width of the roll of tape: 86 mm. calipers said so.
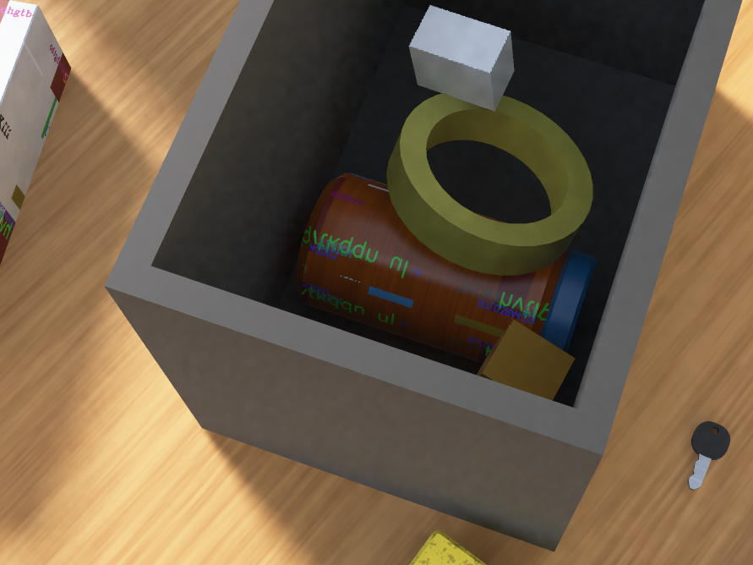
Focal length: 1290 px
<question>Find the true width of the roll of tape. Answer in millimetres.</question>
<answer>86 mm wide.</answer>
